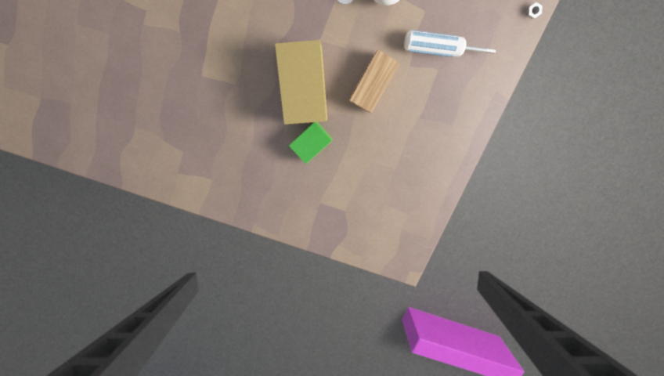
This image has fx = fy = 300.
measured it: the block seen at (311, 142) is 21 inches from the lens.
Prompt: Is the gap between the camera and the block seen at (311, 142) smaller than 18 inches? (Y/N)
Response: N

